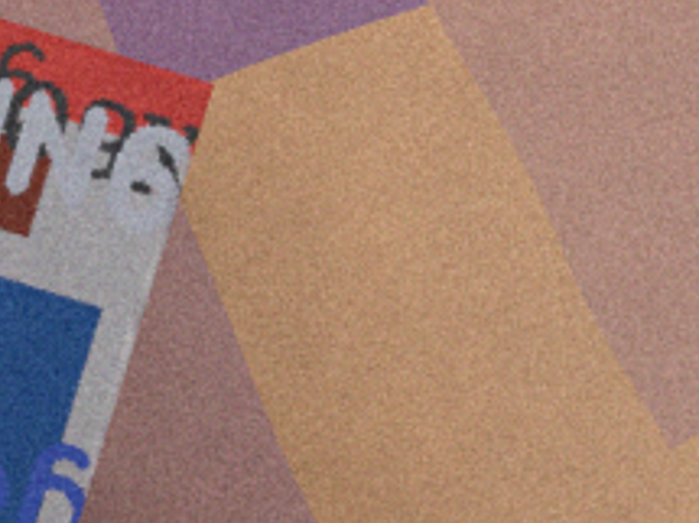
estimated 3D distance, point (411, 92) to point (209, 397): 4cm
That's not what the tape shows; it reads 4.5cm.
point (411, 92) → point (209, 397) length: 4.5cm
